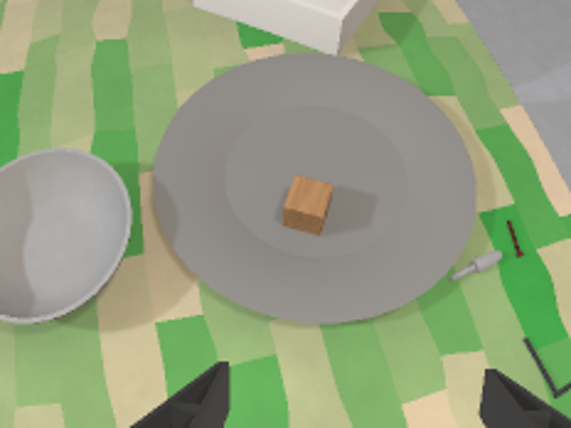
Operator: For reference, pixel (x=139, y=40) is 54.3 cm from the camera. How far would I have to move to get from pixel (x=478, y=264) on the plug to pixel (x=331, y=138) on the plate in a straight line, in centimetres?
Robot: 17.1 cm
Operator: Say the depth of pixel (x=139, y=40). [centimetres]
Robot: According to the information above, 54.3 cm.
